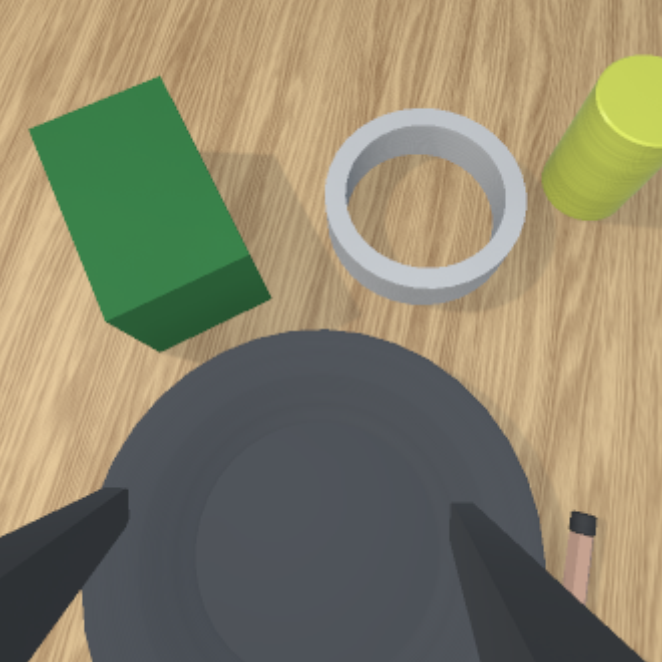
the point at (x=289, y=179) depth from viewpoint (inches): 10.4
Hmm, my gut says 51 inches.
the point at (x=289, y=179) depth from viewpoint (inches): 10.4
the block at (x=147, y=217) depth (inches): 8
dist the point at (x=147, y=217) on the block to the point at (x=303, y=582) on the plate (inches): 6.4
